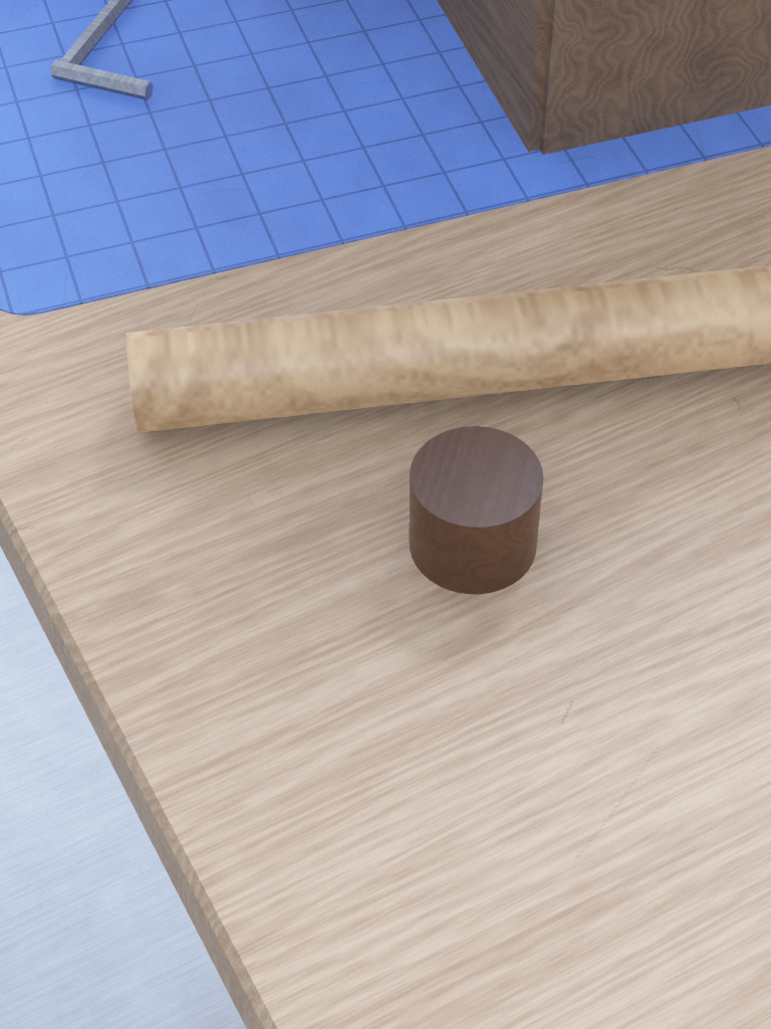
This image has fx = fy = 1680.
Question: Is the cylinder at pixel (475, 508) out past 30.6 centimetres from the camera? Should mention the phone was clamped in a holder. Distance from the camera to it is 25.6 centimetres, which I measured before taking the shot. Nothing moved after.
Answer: No.

